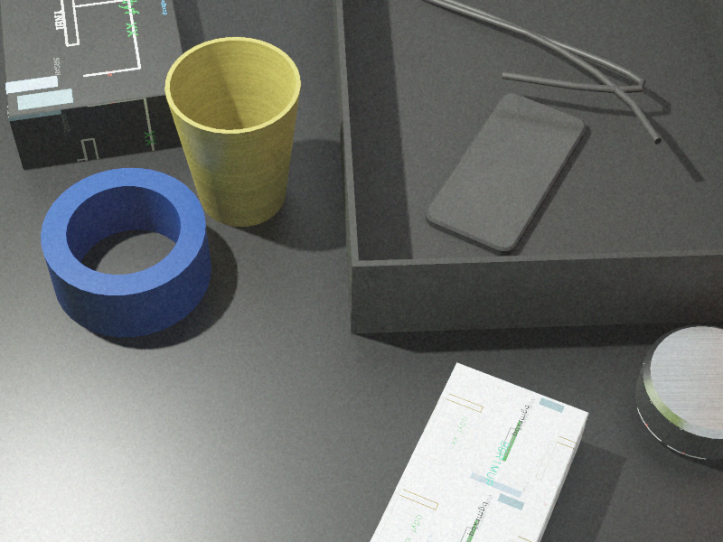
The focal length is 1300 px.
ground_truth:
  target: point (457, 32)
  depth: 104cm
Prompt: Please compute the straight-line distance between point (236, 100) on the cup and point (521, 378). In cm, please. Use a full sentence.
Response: From point (236, 100) on the cup to point (521, 378) it is 28cm.

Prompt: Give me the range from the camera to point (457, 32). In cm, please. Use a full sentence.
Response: In camera coordinates, point (457, 32) has a depth of 104cm.

